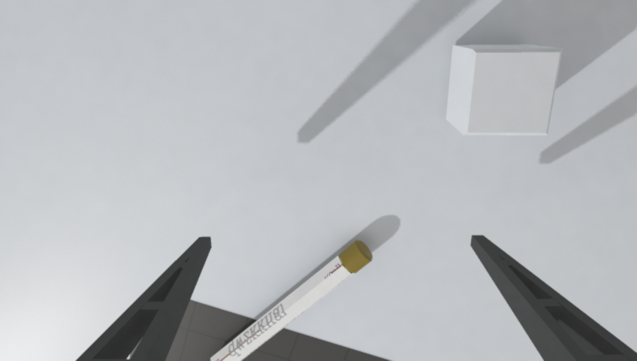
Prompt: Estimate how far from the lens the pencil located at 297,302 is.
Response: Approximately 7.3 inches.

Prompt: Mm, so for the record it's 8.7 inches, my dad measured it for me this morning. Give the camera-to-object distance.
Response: 8.7 inches.

